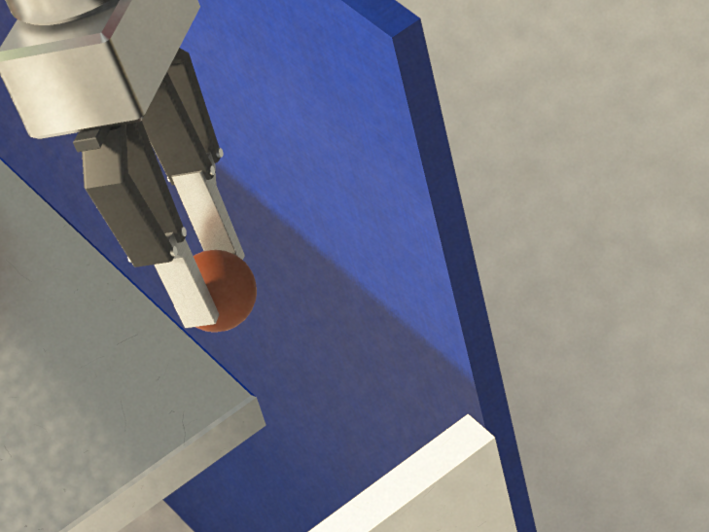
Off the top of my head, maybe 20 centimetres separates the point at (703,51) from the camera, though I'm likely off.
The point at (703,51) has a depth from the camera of 282 centimetres.
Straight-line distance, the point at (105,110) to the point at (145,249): 7.8 centimetres.
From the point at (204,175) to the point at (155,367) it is 29.8 centimetres.
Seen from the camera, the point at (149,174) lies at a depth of 113.9 centimetres.
